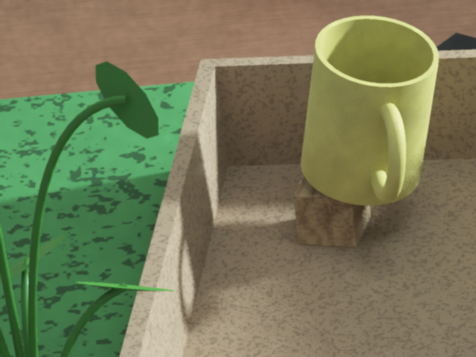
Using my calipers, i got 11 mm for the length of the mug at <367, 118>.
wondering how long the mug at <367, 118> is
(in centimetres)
11 mm can't be right. It looks like about 11 cm.
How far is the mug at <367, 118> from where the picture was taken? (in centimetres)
163 cm
